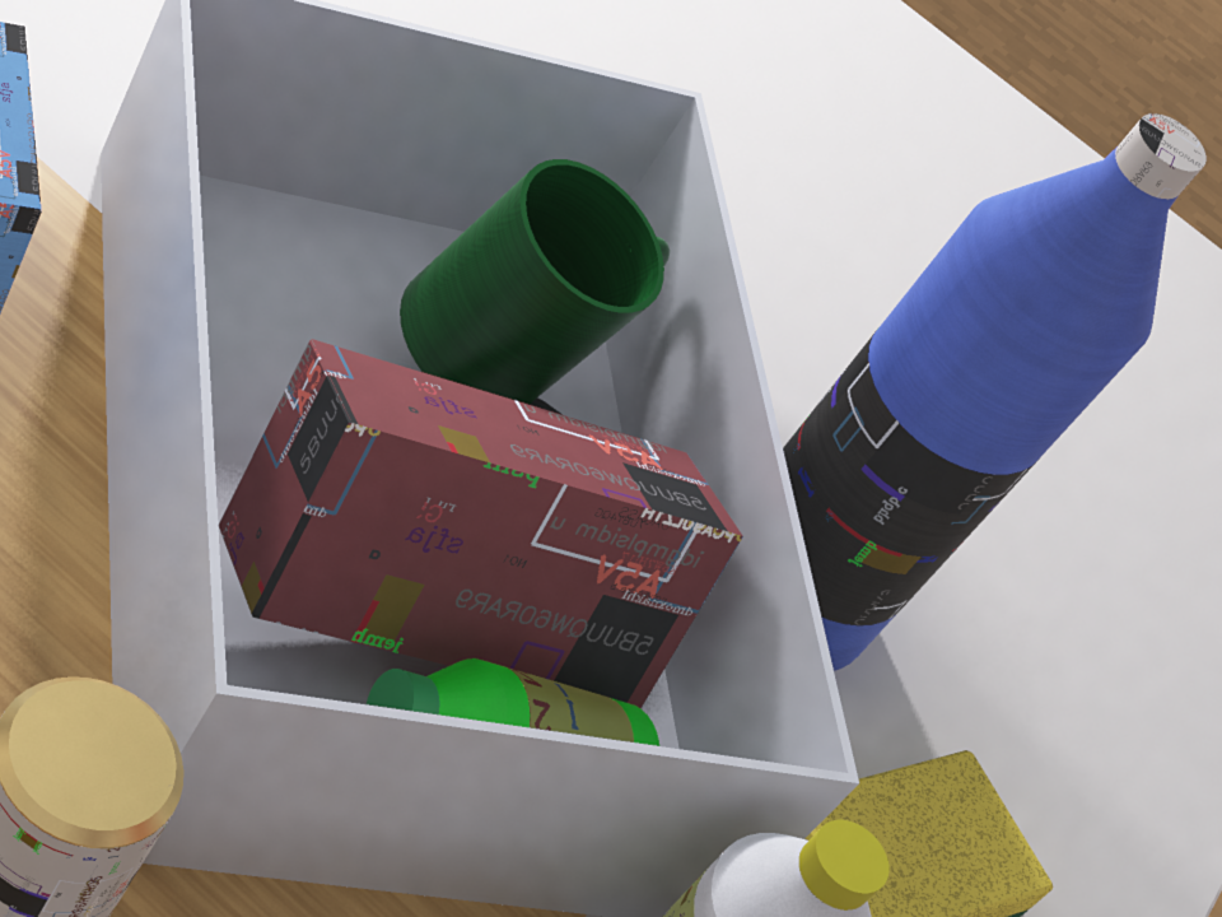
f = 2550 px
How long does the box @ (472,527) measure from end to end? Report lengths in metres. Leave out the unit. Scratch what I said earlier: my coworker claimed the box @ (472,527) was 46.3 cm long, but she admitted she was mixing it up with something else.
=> 0.197
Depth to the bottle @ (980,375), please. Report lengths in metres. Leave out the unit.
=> 1.03
